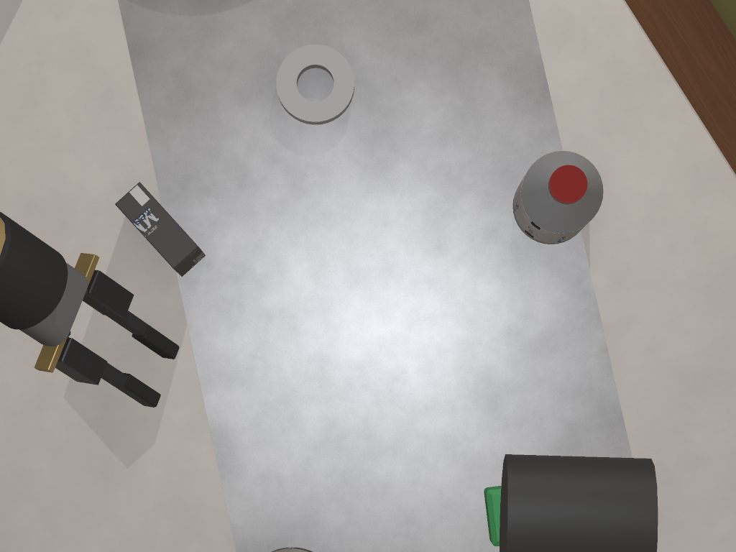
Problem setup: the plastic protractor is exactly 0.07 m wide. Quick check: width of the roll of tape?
0.07 m
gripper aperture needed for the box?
0.03 m
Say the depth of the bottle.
1.92 m
